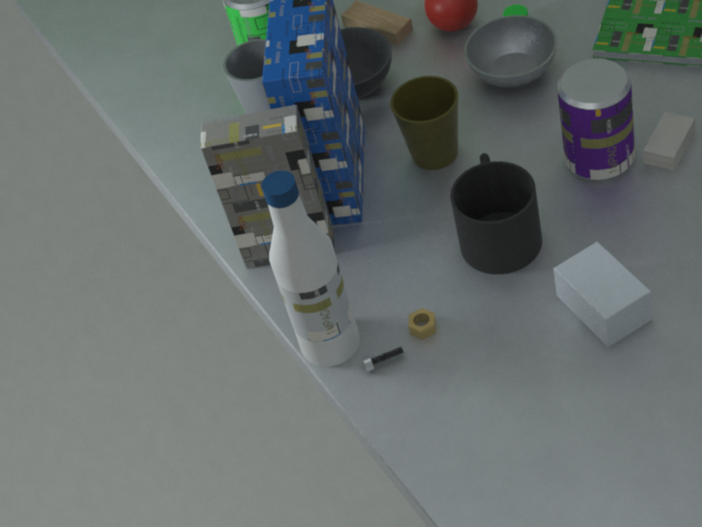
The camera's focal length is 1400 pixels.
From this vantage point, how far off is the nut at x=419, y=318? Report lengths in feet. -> 4.6 feet
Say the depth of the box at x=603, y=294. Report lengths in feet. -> 4.3 feet
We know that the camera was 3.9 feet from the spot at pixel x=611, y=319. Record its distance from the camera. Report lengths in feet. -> 3.9 feet
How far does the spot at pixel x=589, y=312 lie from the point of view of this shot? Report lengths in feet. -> 4 feet
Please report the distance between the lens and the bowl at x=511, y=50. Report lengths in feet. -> 4.9 feet
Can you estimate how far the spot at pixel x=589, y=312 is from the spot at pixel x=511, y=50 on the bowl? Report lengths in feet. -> 1.3 feet
